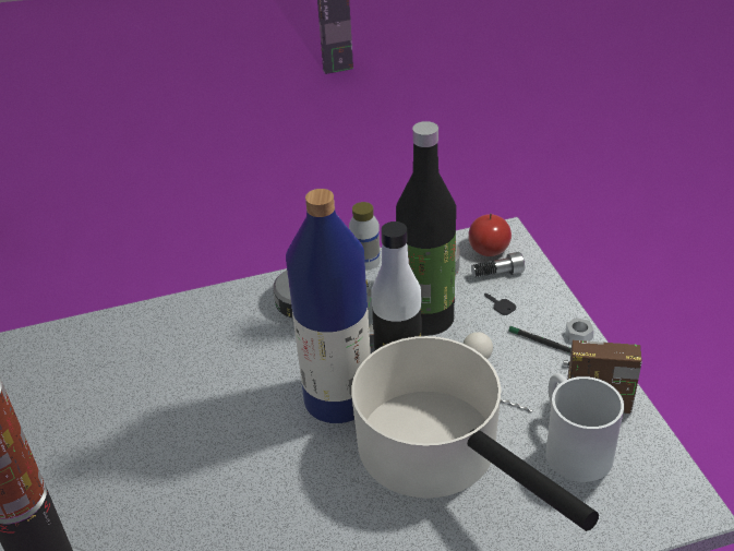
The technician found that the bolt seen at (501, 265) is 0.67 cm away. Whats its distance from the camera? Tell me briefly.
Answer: About 136.6 cm, going by the photo. Is 0.67 cm a typo?
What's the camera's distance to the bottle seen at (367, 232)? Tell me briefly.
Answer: It's roughly 136.3 cm from the lens.
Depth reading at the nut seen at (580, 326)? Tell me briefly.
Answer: Somewhere near 128.3 cm.
